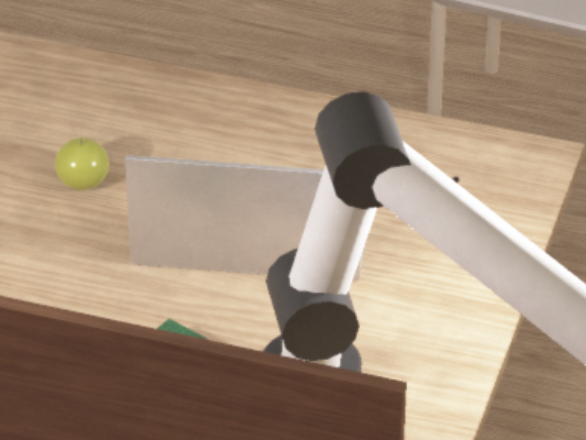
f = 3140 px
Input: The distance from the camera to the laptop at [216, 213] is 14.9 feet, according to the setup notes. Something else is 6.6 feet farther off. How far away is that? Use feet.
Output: 21.5 feet.
